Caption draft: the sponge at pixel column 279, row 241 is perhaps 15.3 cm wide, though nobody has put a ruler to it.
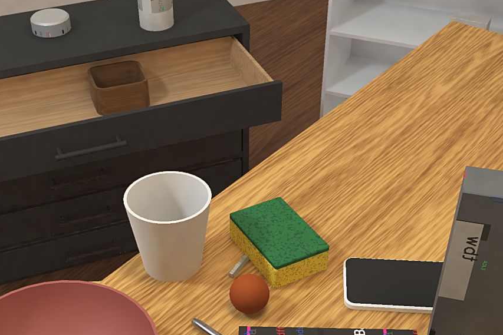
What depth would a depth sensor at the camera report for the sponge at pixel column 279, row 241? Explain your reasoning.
Real span ≈ 7.3 cm
Edges: (253, 263), (303, 219)
Span in pixels = √((303 - 253)² + (263 - 219)²) = 67 px
Focal length ≈ 780 px
Depth = focal length × real span / span in pixels = 780 × 7.3 / 67 = 85.0 cm
